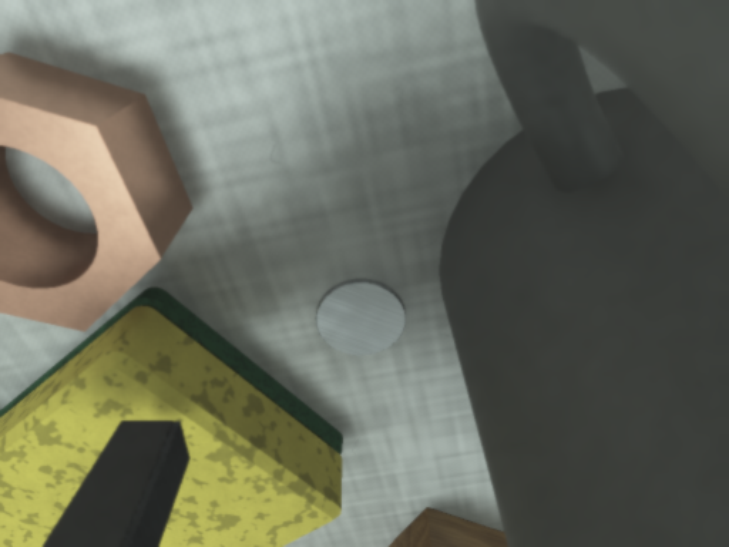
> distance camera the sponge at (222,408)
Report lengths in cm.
10.4 centimetres.
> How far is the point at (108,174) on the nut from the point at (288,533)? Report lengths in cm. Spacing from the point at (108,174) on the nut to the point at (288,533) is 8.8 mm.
About 8.8 centimetres, going by the photo. Is 8.8 mm a typo?
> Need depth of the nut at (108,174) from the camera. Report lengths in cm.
7.6 centimetres.
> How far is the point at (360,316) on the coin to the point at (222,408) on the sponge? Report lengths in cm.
3.5 centimetres.
